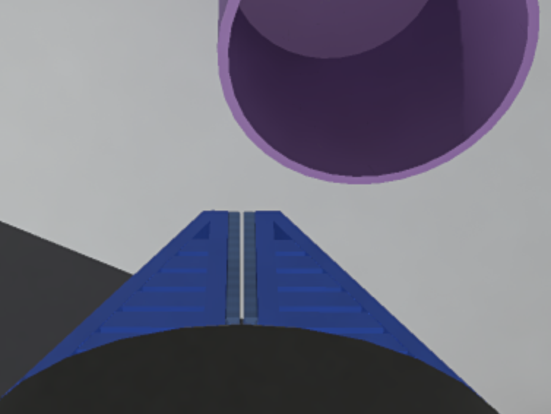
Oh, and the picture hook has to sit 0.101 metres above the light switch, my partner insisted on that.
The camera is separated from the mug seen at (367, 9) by 0.268 metres.
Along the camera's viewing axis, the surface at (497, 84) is 0.205 metres out.
